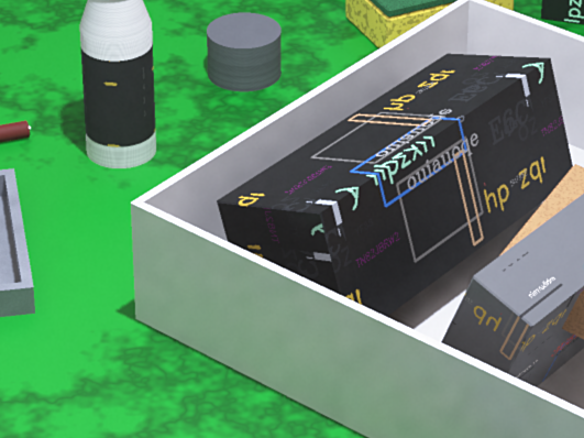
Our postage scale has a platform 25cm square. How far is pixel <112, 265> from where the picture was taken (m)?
Roughly 1.31 m

